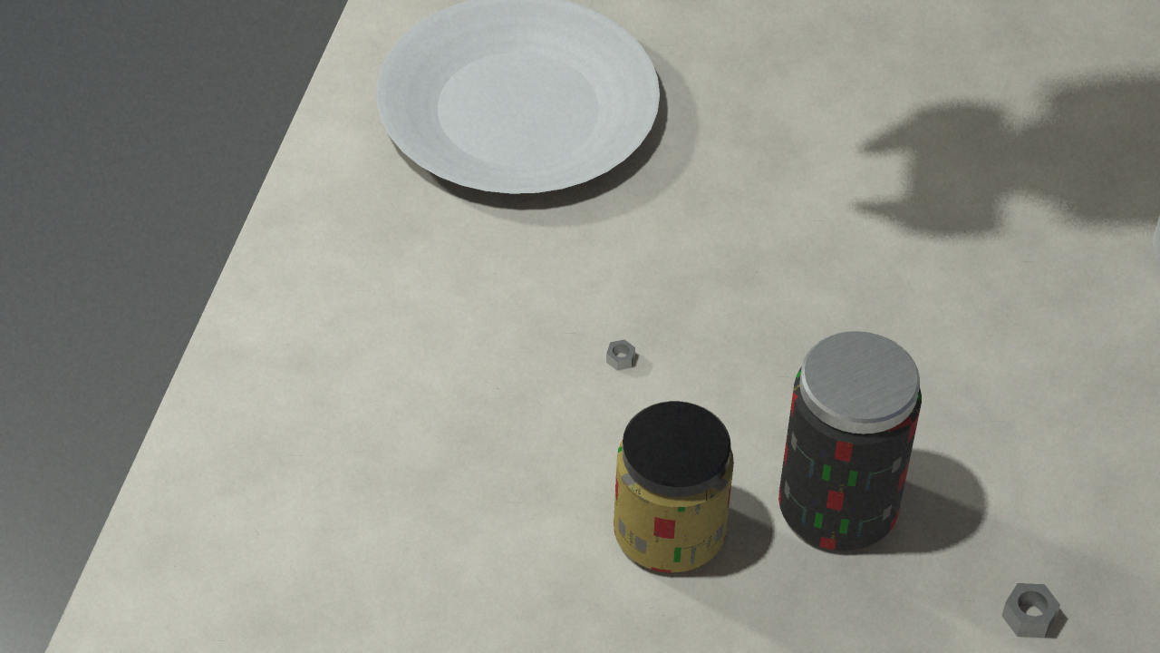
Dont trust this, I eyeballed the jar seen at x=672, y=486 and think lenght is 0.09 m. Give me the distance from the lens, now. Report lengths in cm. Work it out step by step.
True size: about 11.9 cm
Endpoints: (663, 571), (681, 402)
Size in pixels = sqrt((681 - 663)^2 + (571 - 402)^2) = 170 px
Focal length: about 2410 px
Distance = focal length * true size / size in pixels = 2410 * 11.9 / 170 = 168.7 cm
